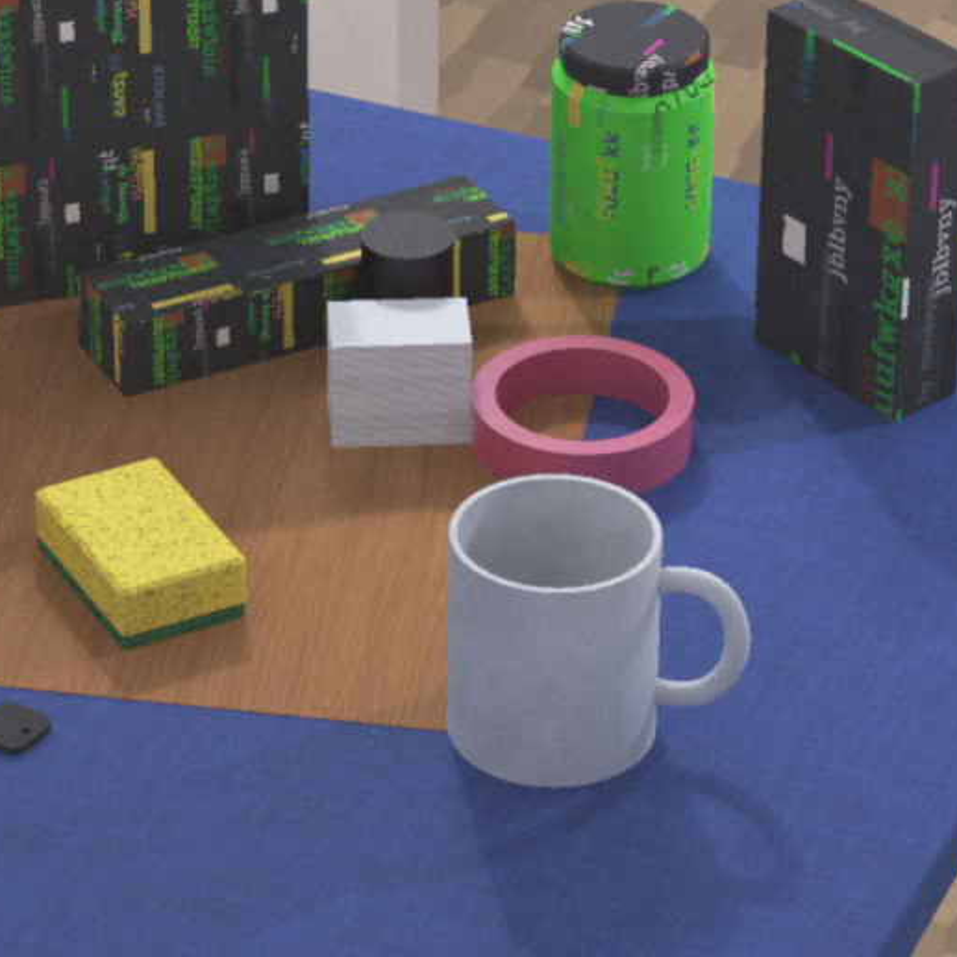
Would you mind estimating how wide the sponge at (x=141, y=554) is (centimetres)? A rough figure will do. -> 6
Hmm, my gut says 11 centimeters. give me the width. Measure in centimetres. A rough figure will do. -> 6
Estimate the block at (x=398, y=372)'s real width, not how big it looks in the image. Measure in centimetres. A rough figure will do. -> 6
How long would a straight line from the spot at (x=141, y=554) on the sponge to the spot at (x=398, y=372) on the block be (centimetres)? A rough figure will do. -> 17
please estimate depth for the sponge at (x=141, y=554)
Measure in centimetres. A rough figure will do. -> 231
